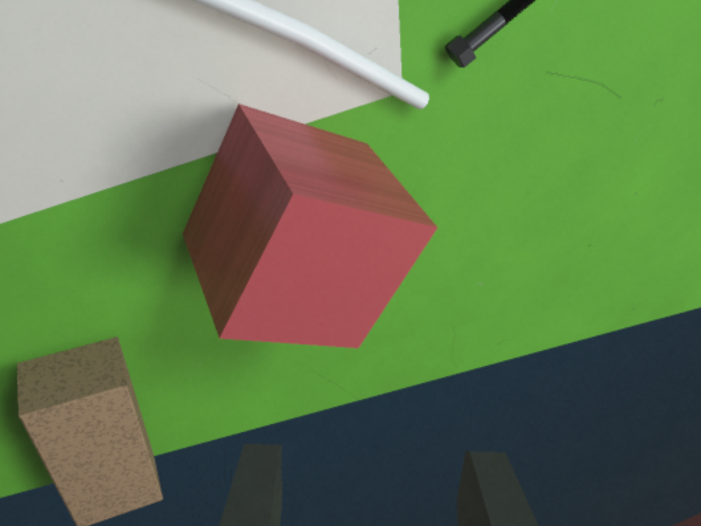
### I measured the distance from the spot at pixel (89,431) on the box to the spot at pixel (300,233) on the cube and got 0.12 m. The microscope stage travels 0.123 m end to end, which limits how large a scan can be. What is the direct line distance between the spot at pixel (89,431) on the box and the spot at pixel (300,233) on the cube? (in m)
0.12 m

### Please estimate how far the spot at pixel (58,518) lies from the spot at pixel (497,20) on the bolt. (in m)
2.03 m

